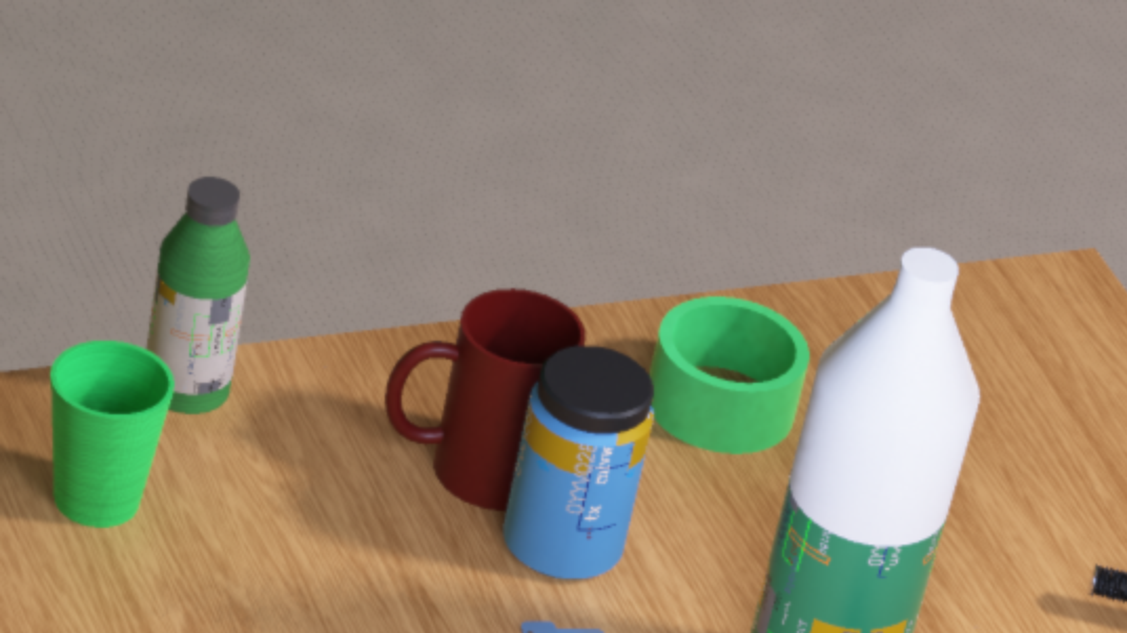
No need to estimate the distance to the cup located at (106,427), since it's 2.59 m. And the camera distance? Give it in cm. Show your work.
Depth ~ 259.0 cm (from the question)
So the depth is 259.0 cm.
